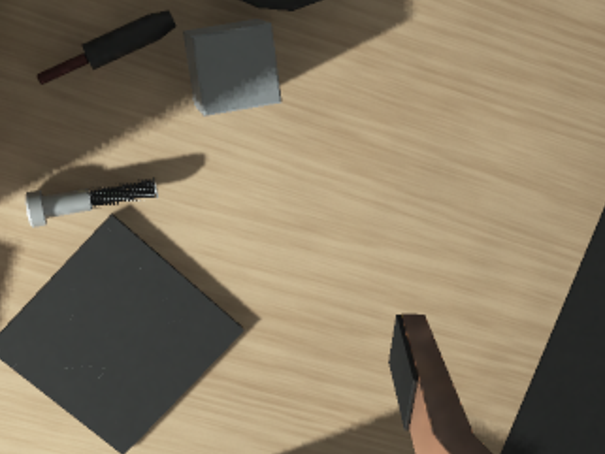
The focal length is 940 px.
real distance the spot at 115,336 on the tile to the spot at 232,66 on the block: 10.9 cm
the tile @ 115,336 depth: 33.8 cm
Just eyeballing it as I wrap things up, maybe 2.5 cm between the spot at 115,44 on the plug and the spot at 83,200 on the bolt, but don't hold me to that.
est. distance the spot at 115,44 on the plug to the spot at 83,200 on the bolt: 5.4 cm
